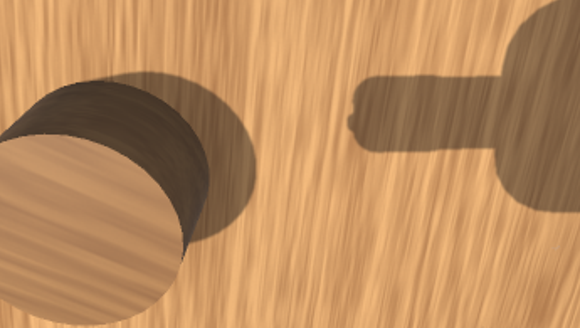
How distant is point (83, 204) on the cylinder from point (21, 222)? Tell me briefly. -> It comes to 0.016 meters.
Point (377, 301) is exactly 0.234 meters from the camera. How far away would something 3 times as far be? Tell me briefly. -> That comes to 0.702 meters.
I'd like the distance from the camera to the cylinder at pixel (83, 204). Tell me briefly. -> Depth: 0.184 meters.
